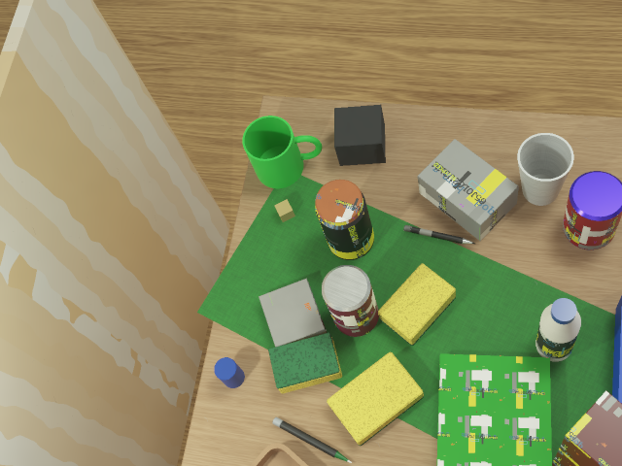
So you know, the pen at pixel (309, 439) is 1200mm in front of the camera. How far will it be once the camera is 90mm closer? 1110mm
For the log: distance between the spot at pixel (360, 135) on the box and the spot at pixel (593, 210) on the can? 348mm
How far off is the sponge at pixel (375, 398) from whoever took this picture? 1188mm
